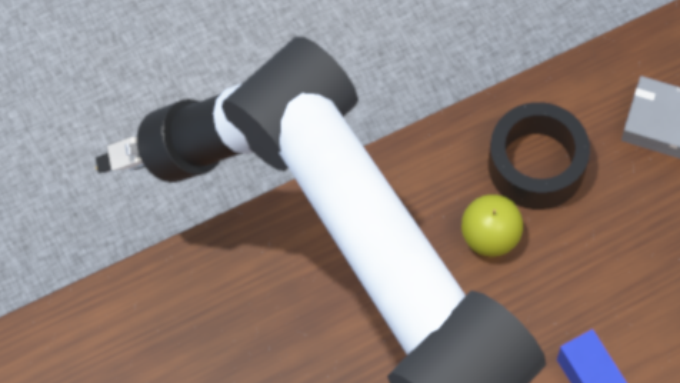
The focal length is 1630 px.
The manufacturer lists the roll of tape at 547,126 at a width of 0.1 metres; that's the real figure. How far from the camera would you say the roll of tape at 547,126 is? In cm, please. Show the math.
True size ≈ 10.0 cm (from the question)
Edge pixels: (489, 155), (589, 155)
Apparent size = 589 - 489 = 100 px
Distance = focal length * true size / apparent size = 1630 * 10.0 / 100 = 163.0 cm
